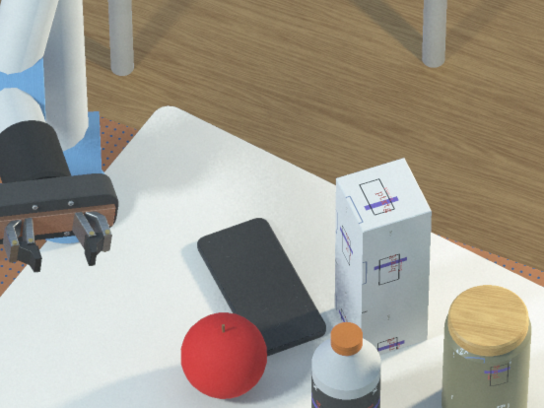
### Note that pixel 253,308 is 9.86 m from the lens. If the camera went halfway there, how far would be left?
4.93 m.

